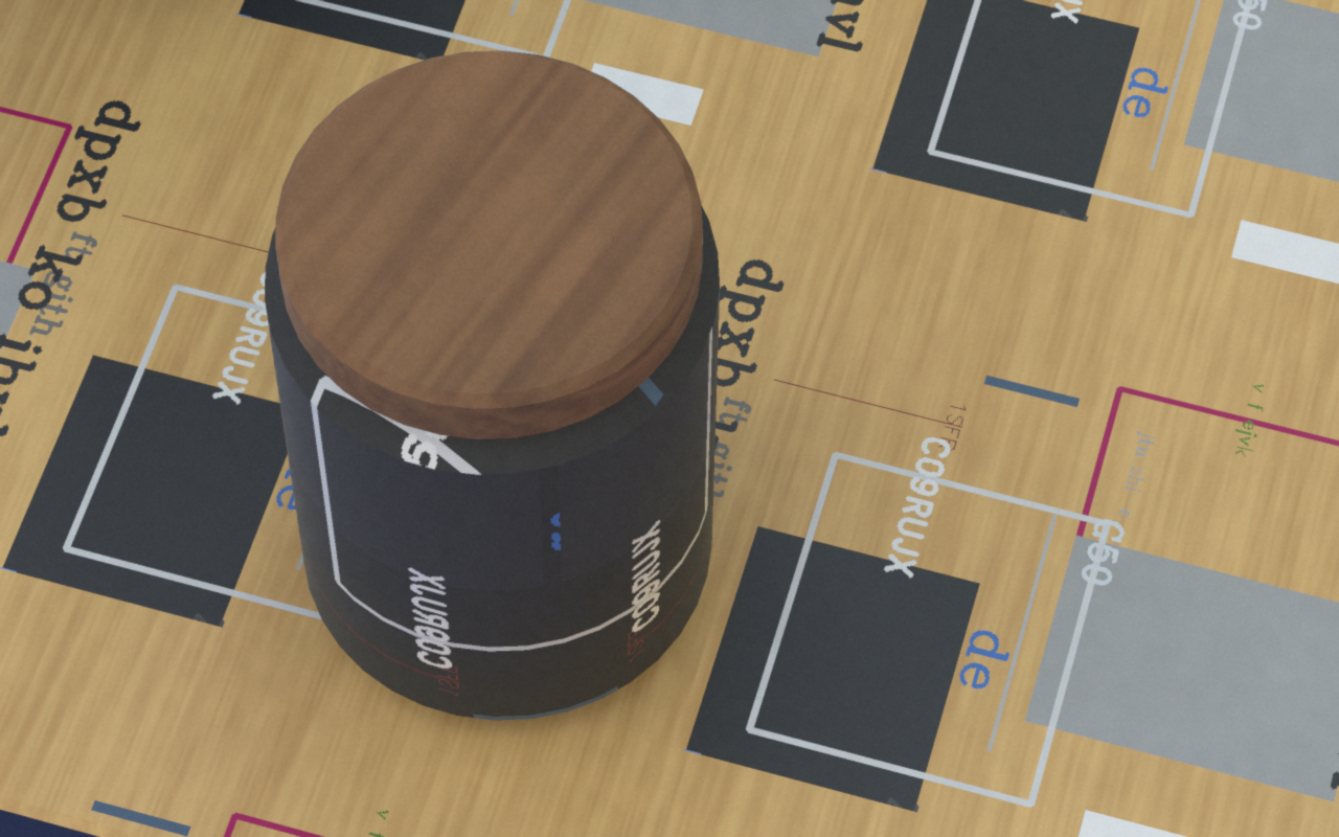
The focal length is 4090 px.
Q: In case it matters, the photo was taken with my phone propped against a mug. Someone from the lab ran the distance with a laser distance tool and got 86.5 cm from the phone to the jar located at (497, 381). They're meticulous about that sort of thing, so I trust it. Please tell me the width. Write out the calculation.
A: Depth = 86.5 cm (your figure)
Edge pixels: (277, 385), (716, 385)
Span in pixels = 716 - 277 = 439 px
Physical span = depth * span in pixels / focal length = 86.5 * 439 / 4090 = 9.3 cm
